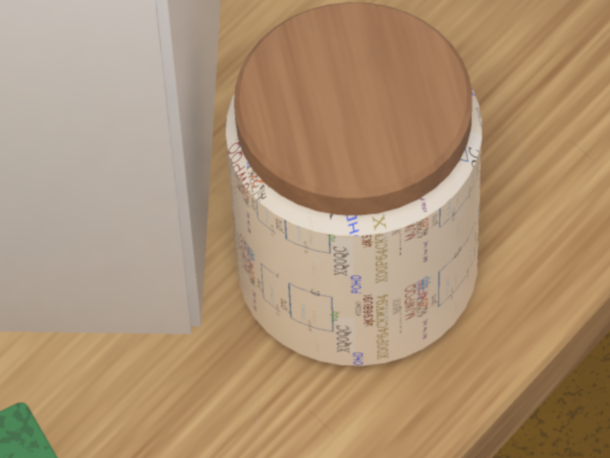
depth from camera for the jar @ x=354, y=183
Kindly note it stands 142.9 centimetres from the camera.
142.9 centimetres.
